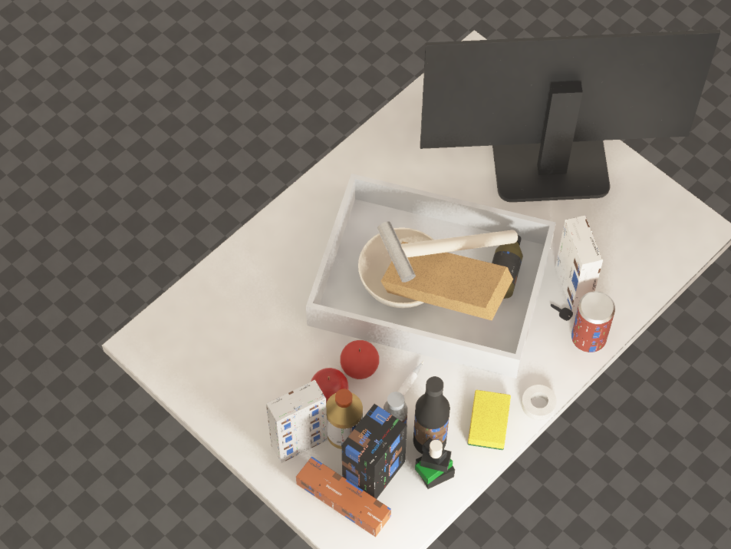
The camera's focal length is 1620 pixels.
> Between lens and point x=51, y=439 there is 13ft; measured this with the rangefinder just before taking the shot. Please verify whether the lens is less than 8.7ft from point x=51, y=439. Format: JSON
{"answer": false}
